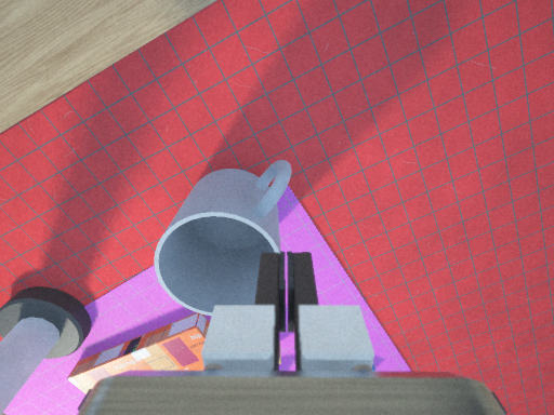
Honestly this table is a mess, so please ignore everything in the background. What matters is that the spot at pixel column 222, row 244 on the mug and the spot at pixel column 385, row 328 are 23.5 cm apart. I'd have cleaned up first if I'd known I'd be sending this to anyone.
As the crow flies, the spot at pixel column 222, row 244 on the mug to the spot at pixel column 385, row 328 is 23.5 cm.
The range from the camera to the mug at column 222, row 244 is 30.5 cm.
